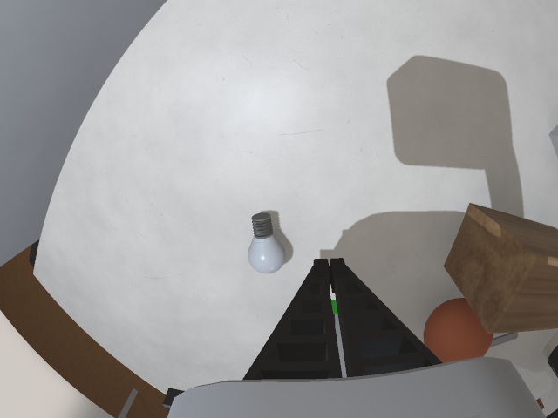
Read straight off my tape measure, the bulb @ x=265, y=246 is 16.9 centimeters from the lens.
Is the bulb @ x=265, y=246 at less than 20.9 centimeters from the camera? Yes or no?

yes

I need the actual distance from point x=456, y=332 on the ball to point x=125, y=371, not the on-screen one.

290 centimeters

